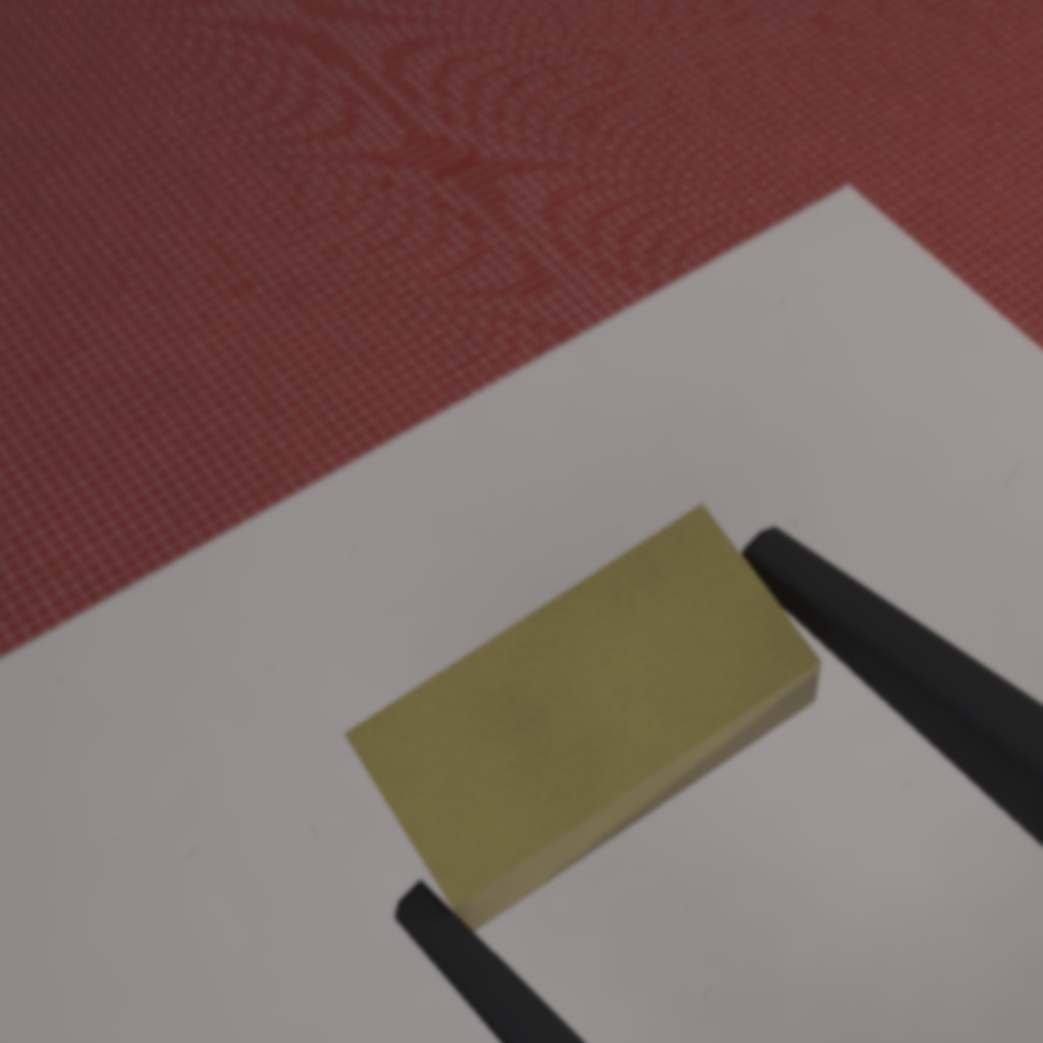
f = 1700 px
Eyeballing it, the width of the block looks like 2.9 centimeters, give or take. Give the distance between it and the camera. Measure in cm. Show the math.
Actual size ≈ 3.8 cm
Edges: (525, 618), (653, 810)
Apparent size = √((653 − 525)² + (810 − 618)²) = 231 px
Depth = focal length × actual size ÷ apparent size = 1700 × 3.8 ÷ 231 = 28.0 cm
